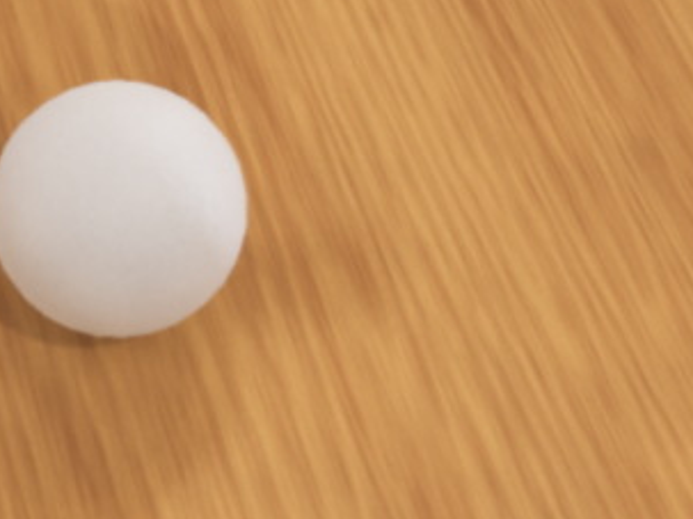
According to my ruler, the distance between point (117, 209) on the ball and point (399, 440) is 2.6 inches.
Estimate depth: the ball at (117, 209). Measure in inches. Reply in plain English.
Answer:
Depth: 6.6 inches.
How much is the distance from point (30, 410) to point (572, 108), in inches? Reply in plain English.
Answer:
Straight line: 4.9 inches.
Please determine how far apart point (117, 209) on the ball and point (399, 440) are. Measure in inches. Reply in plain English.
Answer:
Straight line: 2.6 inches.
